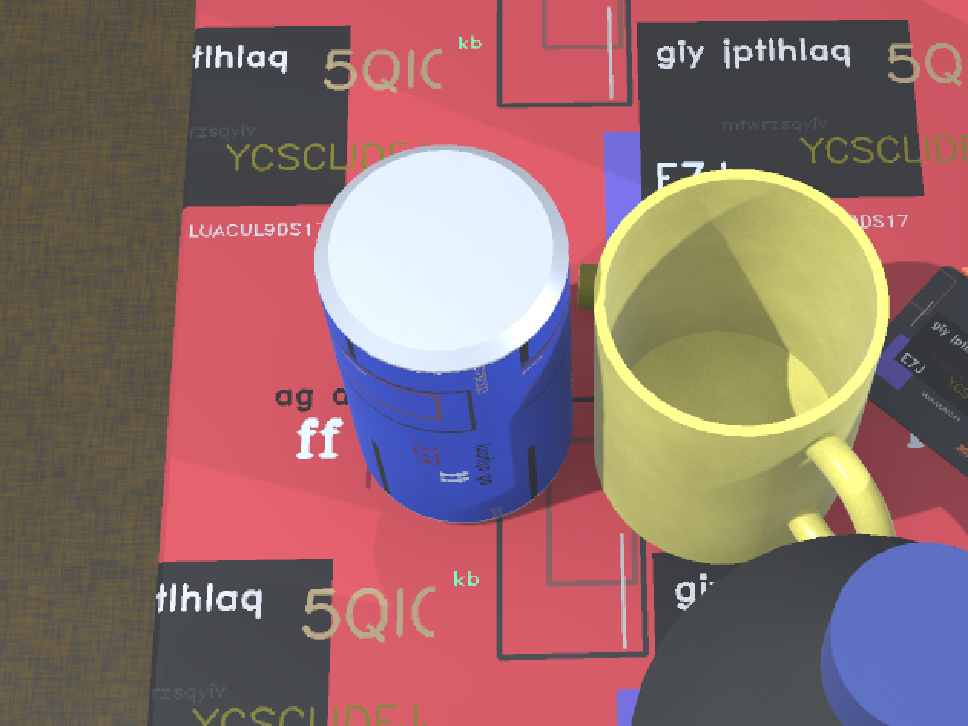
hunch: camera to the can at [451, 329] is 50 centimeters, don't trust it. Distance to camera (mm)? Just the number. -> 547
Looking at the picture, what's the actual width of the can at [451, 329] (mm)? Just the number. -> 63
